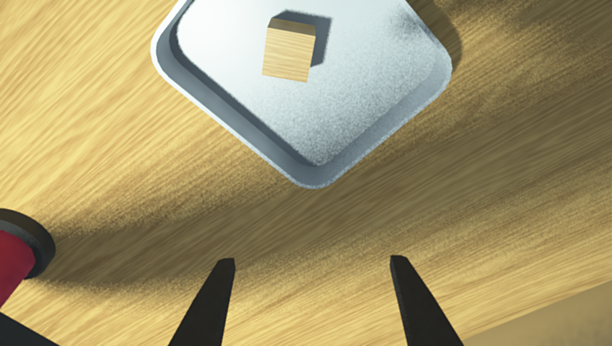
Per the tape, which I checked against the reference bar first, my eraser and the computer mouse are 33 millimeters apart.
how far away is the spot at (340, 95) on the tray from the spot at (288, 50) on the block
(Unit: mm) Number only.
73
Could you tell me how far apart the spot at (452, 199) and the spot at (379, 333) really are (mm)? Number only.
224
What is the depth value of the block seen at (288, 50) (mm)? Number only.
289
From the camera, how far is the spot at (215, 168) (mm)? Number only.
388
